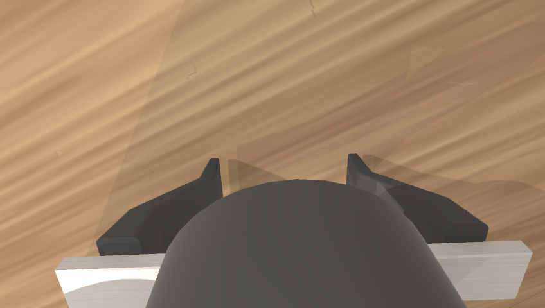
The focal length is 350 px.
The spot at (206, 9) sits 126 mm from the camera.
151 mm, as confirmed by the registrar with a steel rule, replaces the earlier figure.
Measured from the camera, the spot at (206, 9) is 151 mm away.
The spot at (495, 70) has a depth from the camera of 166 mm.
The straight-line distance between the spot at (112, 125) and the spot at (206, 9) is 73 mm.
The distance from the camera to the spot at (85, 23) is 152 mm.
